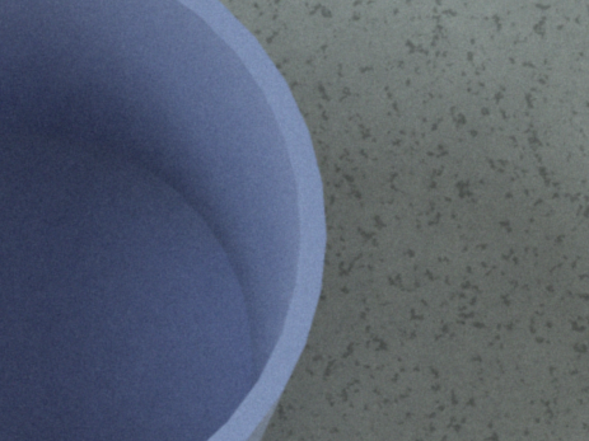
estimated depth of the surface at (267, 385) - 0.309 meters
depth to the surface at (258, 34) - 0.414 meters
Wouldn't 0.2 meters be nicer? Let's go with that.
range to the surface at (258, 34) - 0.414 meters
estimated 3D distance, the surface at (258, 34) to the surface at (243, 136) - 0.075 meters
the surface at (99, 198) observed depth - 0.402 meters
